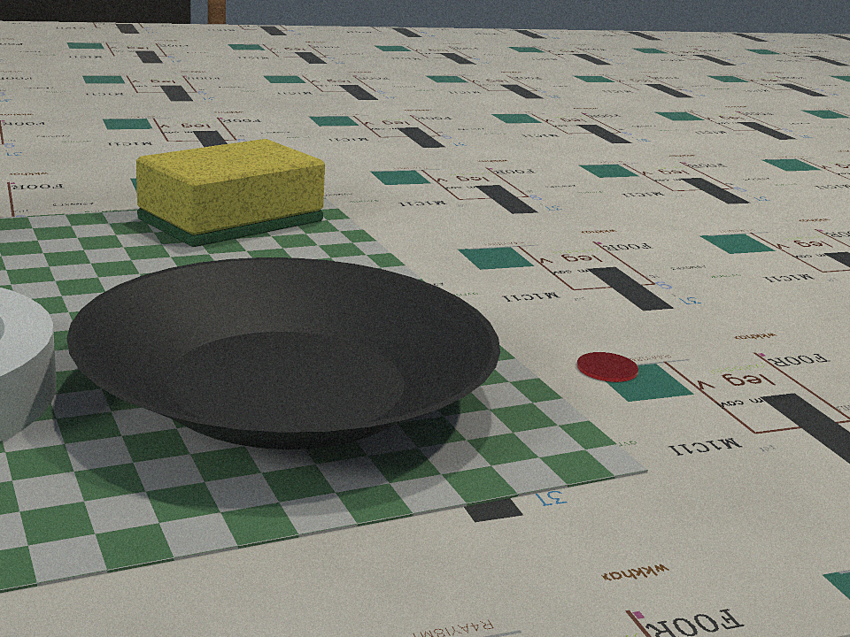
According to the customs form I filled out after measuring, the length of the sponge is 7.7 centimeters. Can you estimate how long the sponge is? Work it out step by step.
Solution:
Physical span ≈ 7.7 cm (your figure)
There's nothing to calculate: the length is 7.7 cm.
